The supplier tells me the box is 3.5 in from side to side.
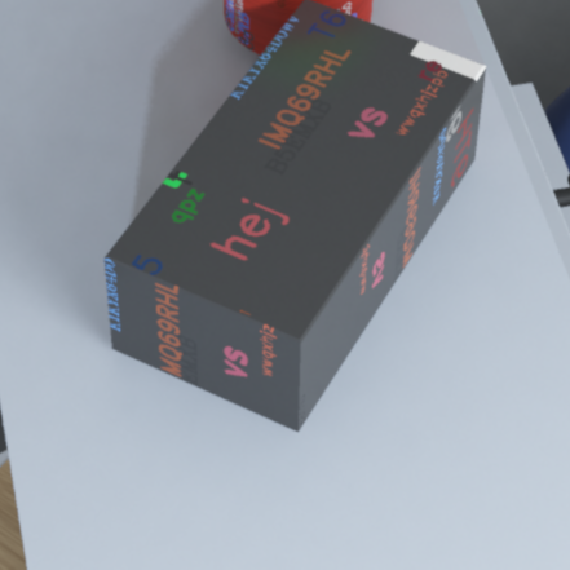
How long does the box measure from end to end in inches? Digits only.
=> 6
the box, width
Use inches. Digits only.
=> 3.5
